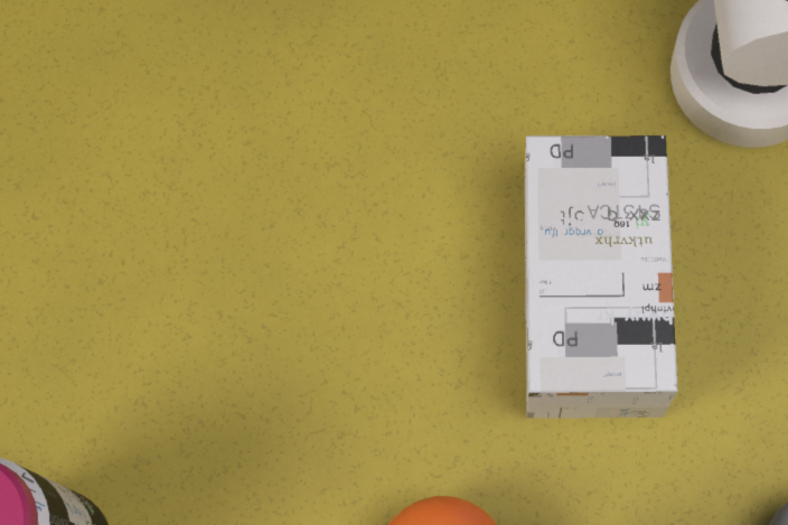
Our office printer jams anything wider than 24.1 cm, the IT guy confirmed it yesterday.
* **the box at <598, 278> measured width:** 6.8 cm
